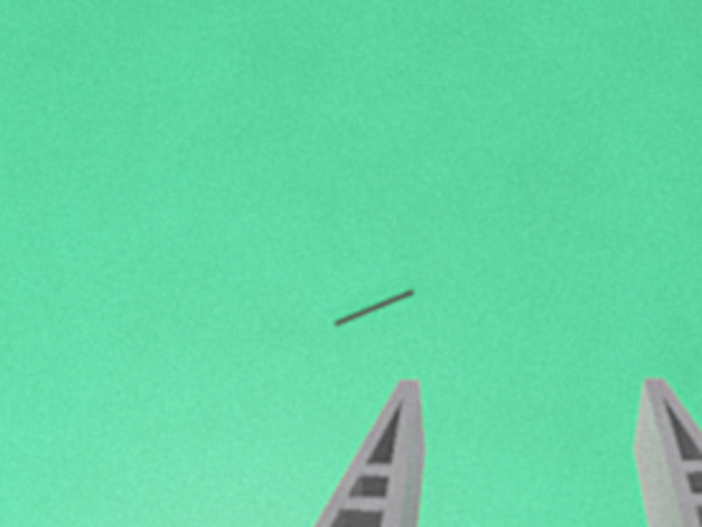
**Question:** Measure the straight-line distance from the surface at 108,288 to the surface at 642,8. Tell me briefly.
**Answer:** Somewhere around 336 mm.

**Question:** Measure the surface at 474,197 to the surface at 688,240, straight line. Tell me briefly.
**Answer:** Close to 121 mm.

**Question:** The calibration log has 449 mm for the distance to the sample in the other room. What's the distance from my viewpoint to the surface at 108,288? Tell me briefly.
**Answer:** 398 mm.

